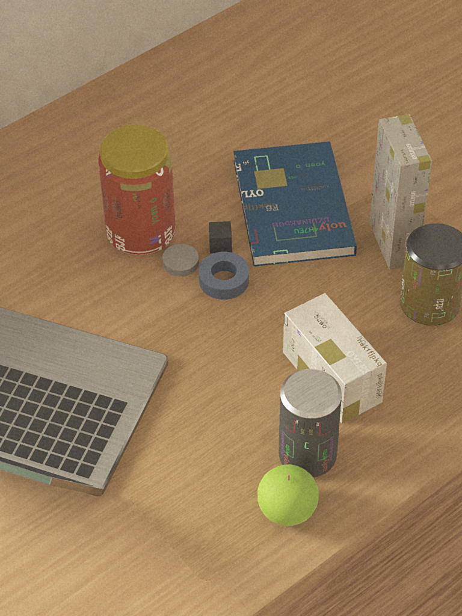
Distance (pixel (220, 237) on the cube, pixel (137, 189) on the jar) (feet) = 0.4
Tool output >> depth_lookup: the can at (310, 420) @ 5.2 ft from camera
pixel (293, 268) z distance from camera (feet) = 6.2
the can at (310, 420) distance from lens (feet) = 5.2
